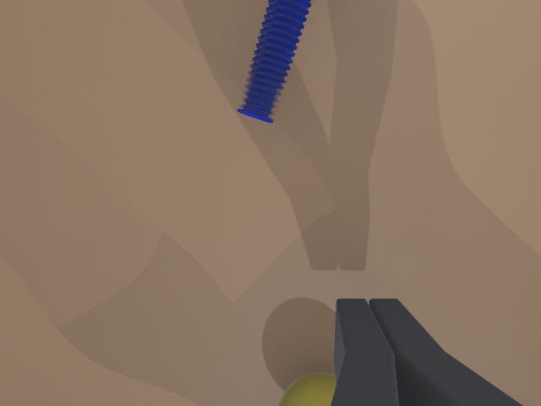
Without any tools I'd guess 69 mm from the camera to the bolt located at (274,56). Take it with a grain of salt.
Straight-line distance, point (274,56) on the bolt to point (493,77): 60 mm.
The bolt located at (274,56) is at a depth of 78 mm.
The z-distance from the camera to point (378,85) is 93 mm.
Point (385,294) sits 109 mm from the camera.
